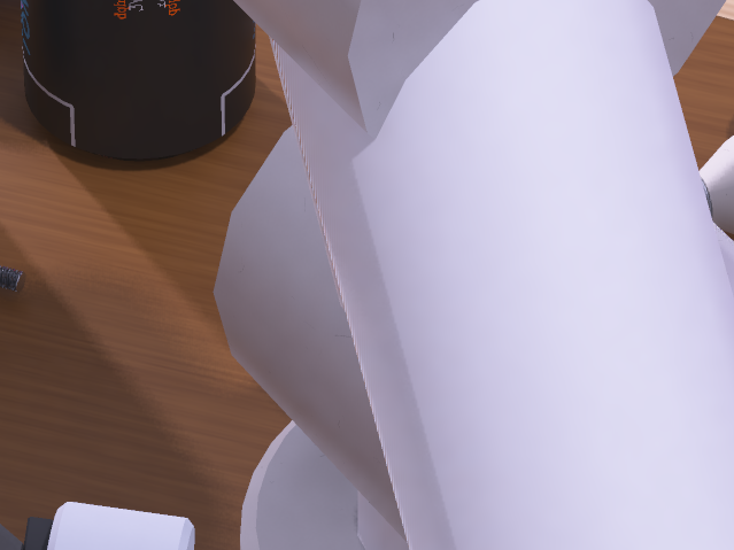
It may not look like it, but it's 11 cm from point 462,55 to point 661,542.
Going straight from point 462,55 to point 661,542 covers 11 cm.
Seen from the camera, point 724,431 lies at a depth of 115.7 cm.
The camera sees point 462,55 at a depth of 115.3 cm.
